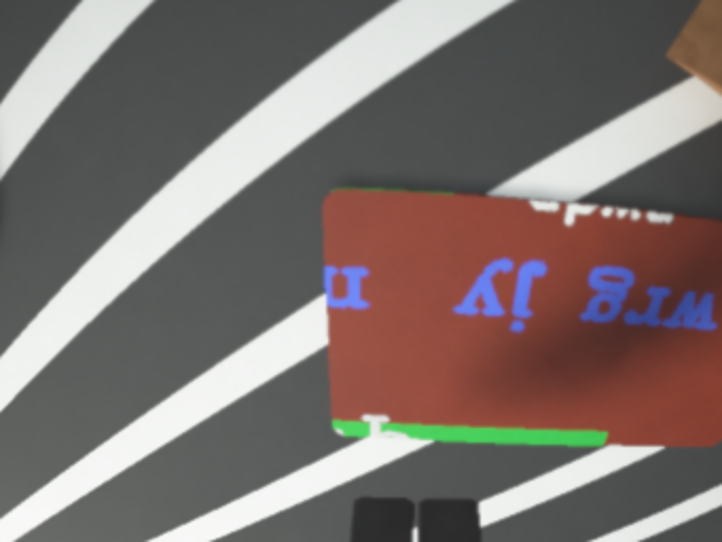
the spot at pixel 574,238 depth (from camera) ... 9.5 centimeters
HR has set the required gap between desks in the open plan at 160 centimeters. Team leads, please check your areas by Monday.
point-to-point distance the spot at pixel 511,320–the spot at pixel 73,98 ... 8.4 centimeters
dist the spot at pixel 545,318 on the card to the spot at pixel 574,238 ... 1.6 centimeters
